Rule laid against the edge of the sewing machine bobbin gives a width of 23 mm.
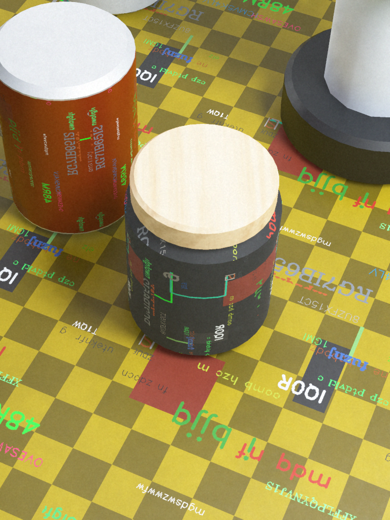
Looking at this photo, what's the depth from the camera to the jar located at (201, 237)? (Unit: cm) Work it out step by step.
Actual size ~ 7.3 cm
Edges: (126, 243), (278, 236)
Size in pixels = sqrt((278 - 126)**2 + (243 - 236)**2) = 152 px
Focal length ~ 1050 px
Distance from the camera = focal length * actual size / size in pixels = 1050 * 7.3 / 152 = 50.4 cm
